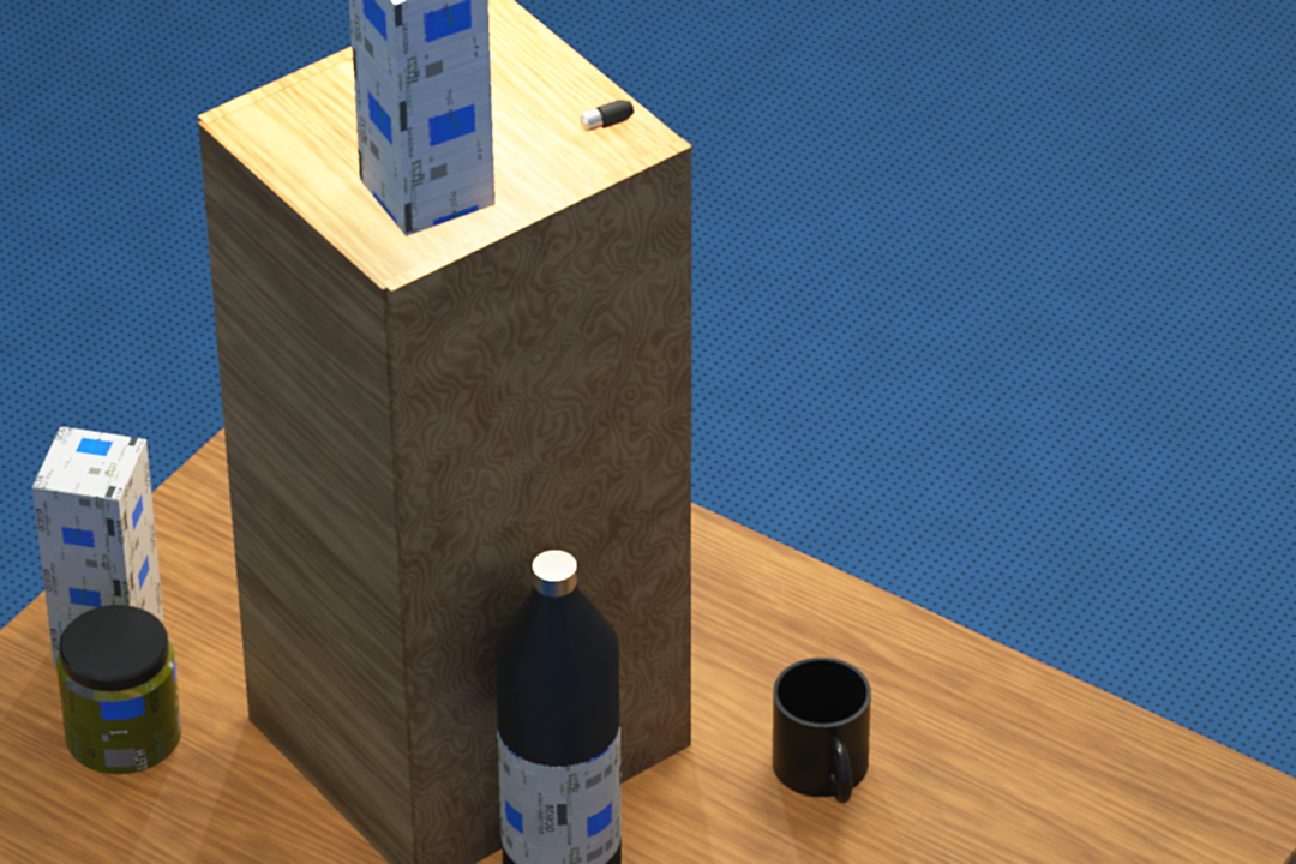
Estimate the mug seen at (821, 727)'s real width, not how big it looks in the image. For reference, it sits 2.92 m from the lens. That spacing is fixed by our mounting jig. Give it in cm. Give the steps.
Distance = 292.0 cm (from the question)
Edges: (773, 728), (869, 730)
Apparent size = √((869 - 773)² + (730 - 728)²) = 96 px
Focal length ≈ 4970 px
Physical size = distance × apparent size / focal length = 292.0 × 96 / 4970 = 5.6 cm
